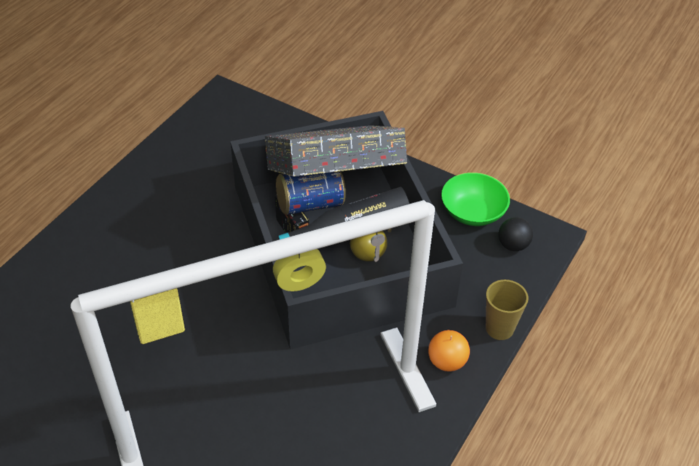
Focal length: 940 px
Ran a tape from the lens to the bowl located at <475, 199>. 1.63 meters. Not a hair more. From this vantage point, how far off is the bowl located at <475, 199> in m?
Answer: 1.63
